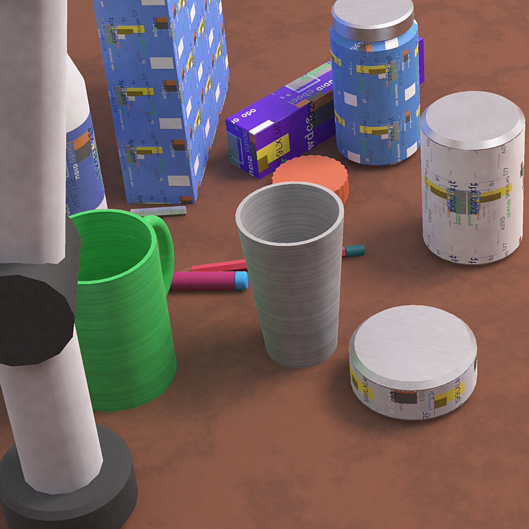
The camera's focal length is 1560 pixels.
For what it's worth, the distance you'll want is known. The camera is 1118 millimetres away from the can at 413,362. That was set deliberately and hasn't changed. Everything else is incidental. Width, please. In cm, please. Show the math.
Distance from the camera = 111.8 cm (as stated)
Edge pixels: (349, 362), (476, 362)
Size in pixels = 476 - 349 = 127 px
Physical size = distance from the camera * size in pixels / focal length = 111.8 * 127 / 1560 = 9.1 cm
